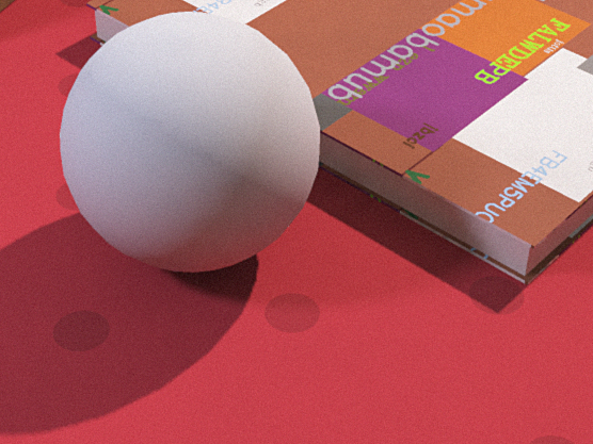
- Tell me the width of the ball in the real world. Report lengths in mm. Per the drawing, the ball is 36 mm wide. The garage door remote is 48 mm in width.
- 36 mm.
